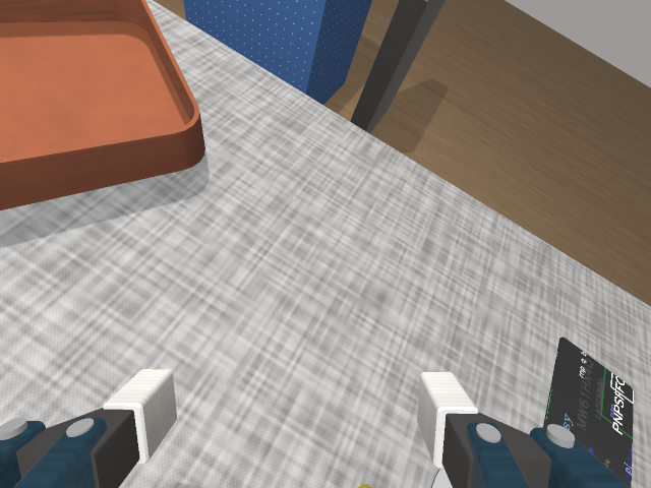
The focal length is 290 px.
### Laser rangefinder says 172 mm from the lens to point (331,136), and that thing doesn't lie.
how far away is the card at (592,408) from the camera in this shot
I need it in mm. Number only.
136

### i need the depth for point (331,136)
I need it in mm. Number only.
172

